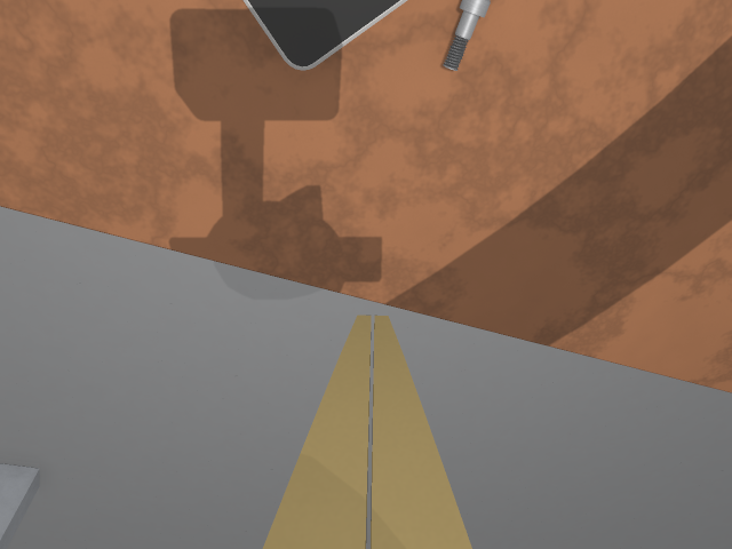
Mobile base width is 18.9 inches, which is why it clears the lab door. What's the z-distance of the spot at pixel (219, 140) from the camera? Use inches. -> About 9.7 inches
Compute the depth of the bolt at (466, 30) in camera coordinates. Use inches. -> About 8.5 inches
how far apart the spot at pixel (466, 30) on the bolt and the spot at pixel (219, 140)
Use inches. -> About 5.2 inches
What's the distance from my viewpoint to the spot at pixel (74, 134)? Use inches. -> About 9.4 inches
